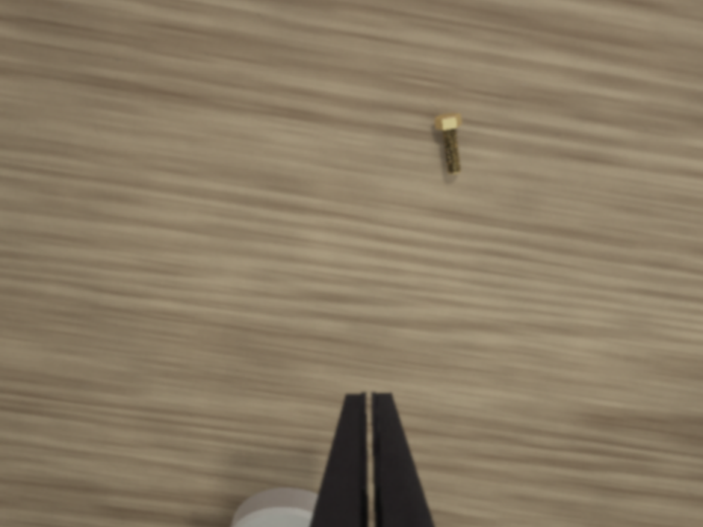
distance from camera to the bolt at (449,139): 28cm
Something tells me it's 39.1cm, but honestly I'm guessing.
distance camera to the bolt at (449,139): 28cm
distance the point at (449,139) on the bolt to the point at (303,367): 17.8cm
